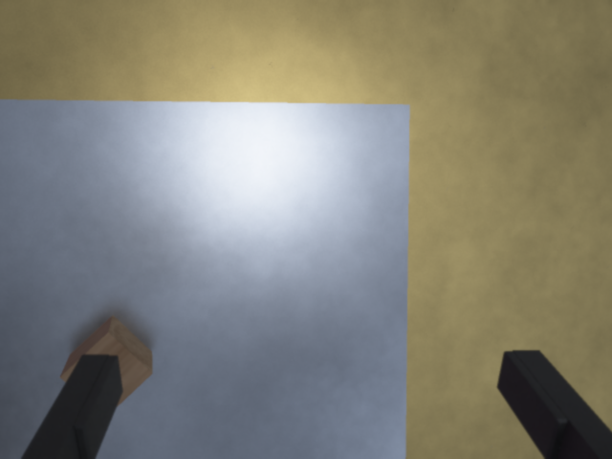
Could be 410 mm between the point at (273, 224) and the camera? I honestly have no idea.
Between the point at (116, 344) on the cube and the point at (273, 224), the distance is 133 mm.
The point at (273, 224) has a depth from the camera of 346 mm.
